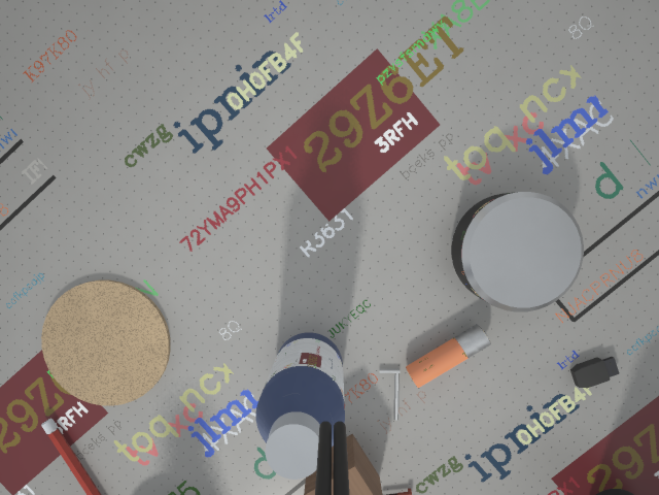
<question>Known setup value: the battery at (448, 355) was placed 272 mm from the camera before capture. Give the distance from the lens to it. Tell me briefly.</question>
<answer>Based on your figure, 272 mm.</answer>
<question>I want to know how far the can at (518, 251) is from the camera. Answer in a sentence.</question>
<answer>It's 249 mm away.</answer>
